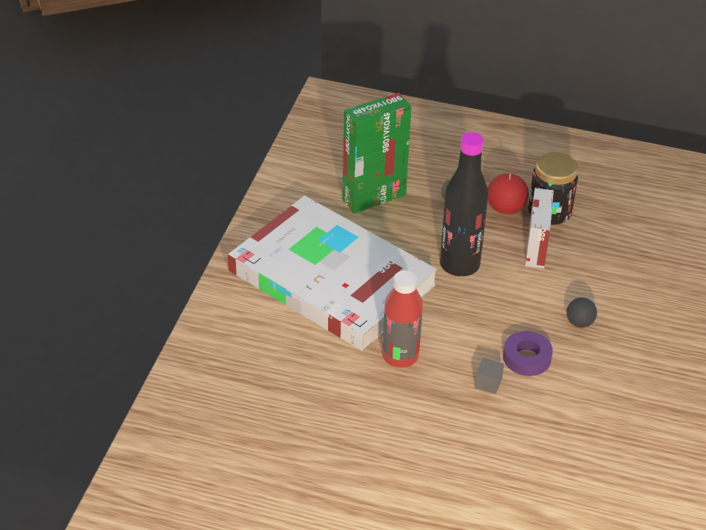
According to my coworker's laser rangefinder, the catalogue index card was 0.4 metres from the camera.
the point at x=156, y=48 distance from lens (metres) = 3.54
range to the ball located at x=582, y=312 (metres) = 1.95
